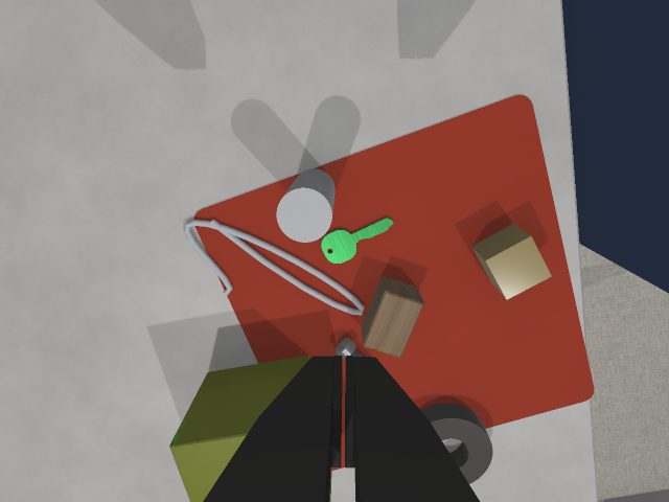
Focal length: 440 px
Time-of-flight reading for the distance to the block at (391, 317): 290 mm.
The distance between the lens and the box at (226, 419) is 277 mm.
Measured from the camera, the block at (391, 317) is 290 mm away.
